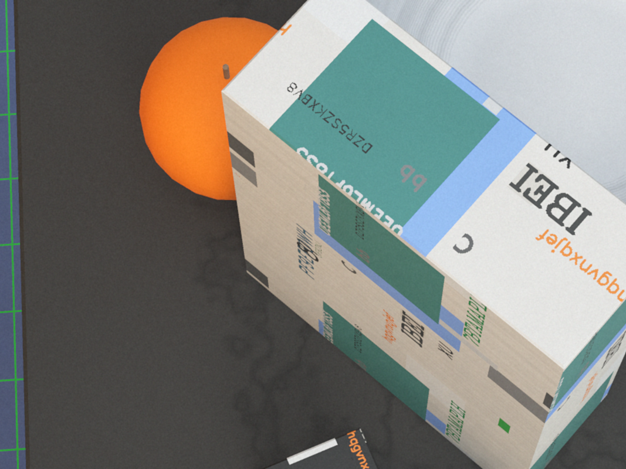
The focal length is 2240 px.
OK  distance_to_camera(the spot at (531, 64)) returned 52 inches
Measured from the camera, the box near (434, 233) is 39.4 inches away.
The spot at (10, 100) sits 103.5 inches from the camera.
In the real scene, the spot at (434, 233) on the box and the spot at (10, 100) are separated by 66.3 inches, point to point.
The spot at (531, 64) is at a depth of 52 inches.
